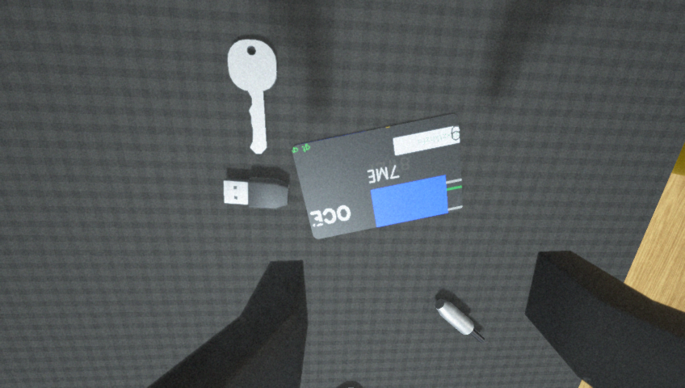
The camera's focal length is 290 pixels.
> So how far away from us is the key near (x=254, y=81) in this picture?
13 centimetres.
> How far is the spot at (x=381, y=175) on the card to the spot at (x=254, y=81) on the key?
8 centimetres.
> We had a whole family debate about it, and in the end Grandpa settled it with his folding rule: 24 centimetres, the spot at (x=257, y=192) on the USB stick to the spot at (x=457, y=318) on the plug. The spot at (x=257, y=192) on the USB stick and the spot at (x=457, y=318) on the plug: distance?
24 centimetres.
